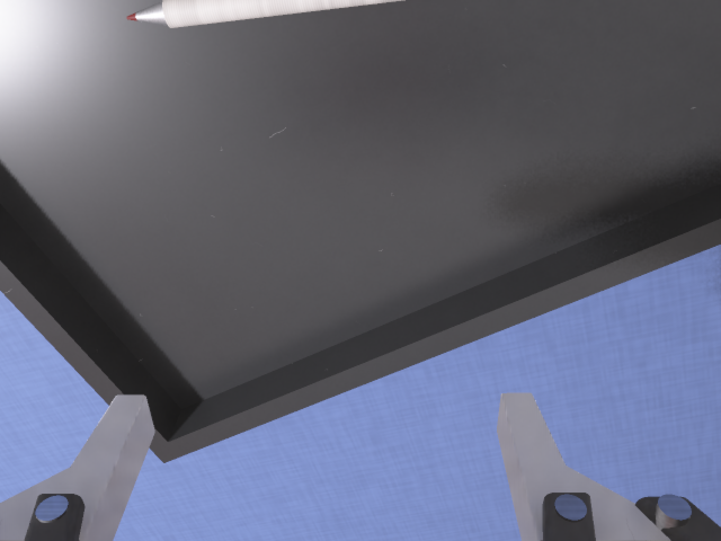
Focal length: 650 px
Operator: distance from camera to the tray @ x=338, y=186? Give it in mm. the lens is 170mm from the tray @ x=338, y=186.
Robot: 170
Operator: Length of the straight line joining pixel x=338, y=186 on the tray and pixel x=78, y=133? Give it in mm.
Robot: 68
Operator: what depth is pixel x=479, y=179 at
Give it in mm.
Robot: 167
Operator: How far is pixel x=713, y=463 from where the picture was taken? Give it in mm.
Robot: 217
